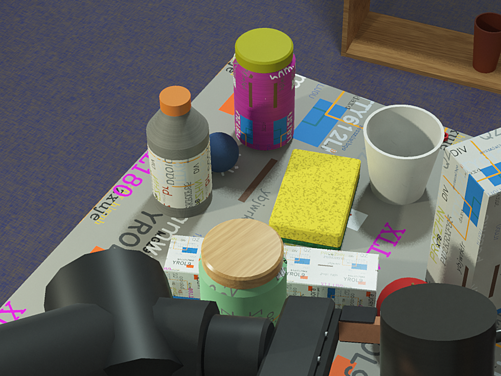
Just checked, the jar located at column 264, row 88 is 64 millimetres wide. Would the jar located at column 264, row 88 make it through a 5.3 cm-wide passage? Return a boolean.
False
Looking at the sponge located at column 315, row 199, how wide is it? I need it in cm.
7.6
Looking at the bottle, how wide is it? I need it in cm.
6.1
